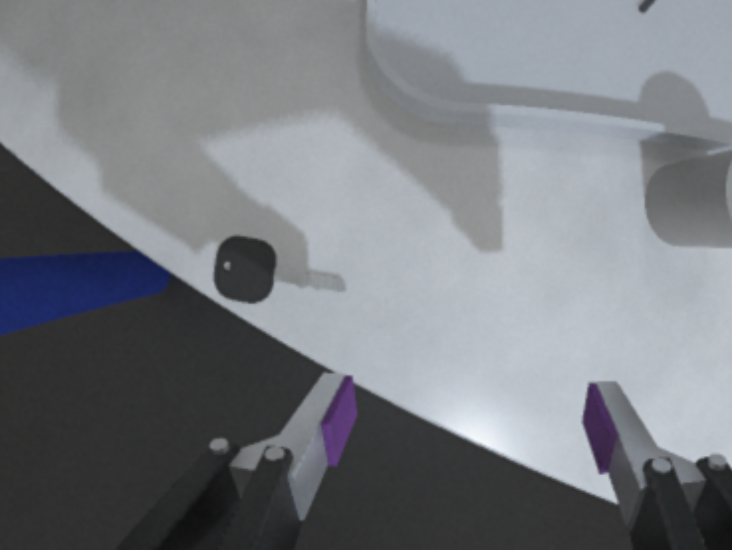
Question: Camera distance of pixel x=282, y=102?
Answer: about 19 centimetres

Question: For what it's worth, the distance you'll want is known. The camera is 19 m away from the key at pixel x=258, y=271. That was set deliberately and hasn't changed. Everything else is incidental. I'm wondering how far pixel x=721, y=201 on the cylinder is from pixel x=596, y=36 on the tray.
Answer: about 10.7 centimetres

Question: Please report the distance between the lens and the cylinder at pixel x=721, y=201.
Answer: about 13.1 centimetres

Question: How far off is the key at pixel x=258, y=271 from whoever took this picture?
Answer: That 19 m doesn't fit this picture. I'd estimate 19.2 centimetres.

